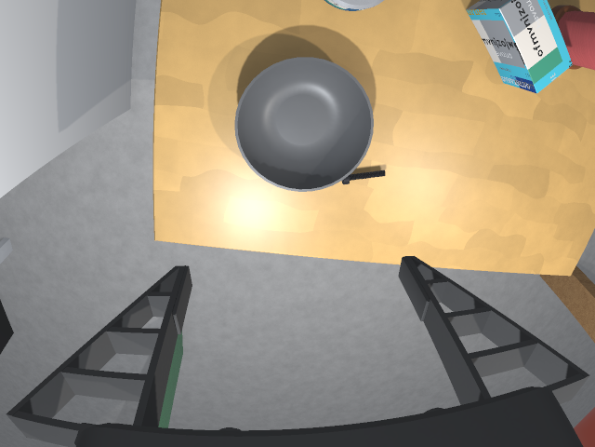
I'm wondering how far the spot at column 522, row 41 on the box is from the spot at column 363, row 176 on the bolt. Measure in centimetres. It comes to 25 centimeters.
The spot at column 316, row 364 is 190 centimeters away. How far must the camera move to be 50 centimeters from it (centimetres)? That would be 140 centimeters.
